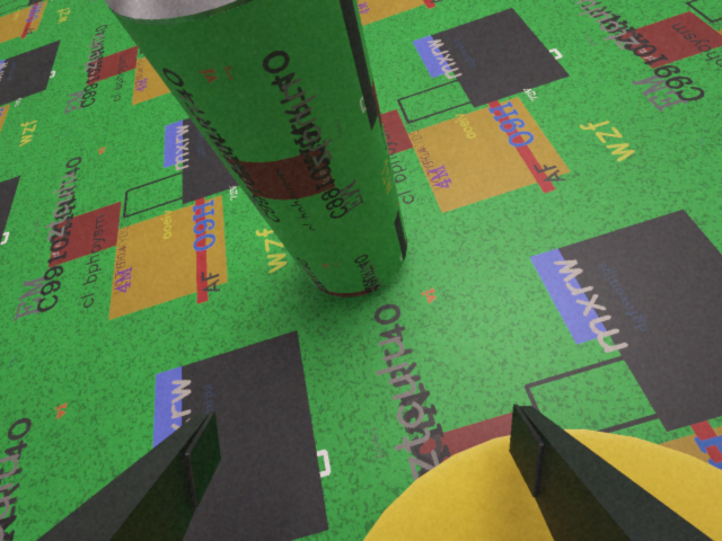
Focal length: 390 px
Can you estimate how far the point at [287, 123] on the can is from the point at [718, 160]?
0.2m
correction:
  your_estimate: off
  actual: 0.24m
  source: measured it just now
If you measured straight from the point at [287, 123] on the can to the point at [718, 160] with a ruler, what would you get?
0.24m
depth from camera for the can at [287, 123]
0.11m
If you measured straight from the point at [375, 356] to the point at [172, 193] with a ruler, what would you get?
0.2m
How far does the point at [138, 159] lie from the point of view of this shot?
0.32m
